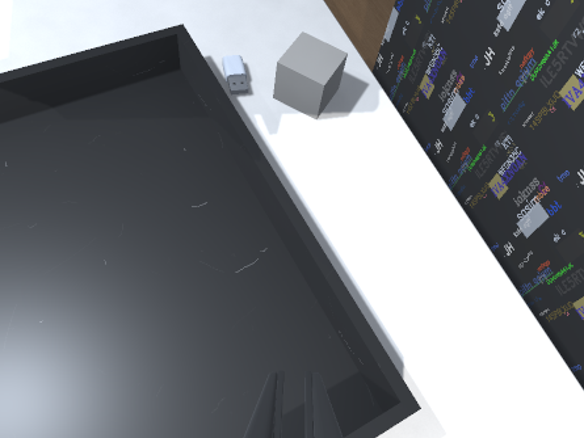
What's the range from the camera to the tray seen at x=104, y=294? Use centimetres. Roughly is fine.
Looks like 29 cm.
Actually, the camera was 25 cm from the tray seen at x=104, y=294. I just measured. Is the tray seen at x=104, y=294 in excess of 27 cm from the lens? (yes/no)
No
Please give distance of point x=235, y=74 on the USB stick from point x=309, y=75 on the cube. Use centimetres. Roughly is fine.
Straight line: 5 cm.
